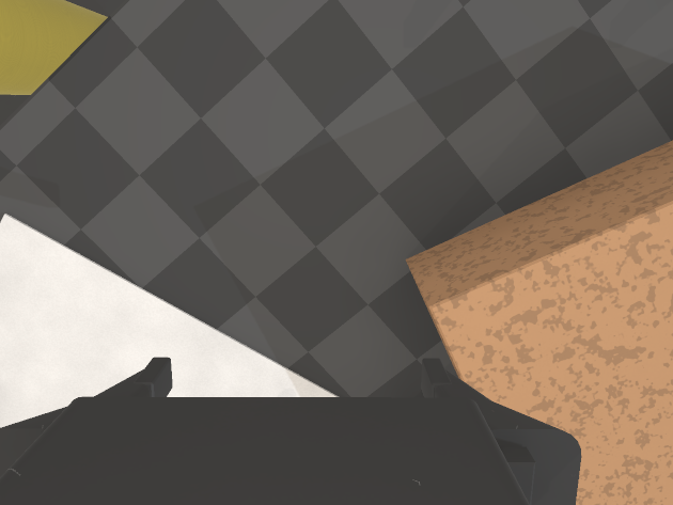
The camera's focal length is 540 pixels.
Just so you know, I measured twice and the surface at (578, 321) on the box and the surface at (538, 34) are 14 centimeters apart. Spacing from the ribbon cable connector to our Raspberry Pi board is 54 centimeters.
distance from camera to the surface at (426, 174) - 28 centimeters
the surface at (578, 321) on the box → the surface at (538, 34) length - 14 centimeters
